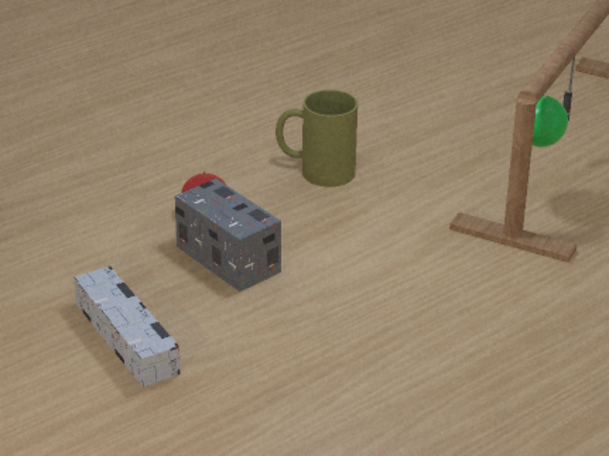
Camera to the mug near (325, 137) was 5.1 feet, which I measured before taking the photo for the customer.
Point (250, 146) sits 5.4 feet from the camera.
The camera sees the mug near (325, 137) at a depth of 5.1 feet.
